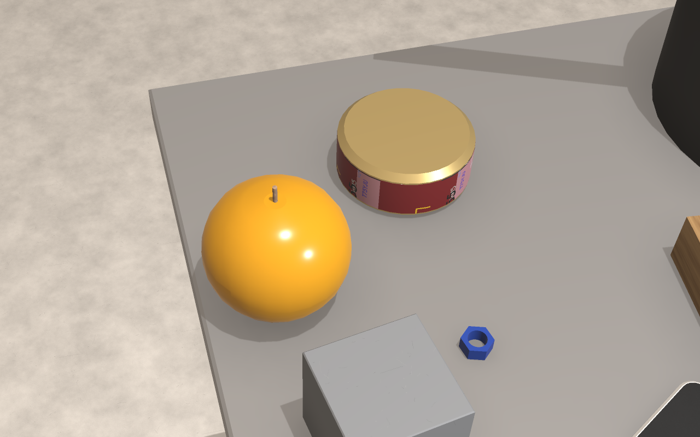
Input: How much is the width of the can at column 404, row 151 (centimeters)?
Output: That'd be about 8.2 centimeters.
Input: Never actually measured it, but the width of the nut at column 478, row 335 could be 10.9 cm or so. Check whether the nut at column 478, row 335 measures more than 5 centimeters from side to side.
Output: nope
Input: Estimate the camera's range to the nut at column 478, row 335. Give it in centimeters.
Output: Estimated at 53.6 centimeters.
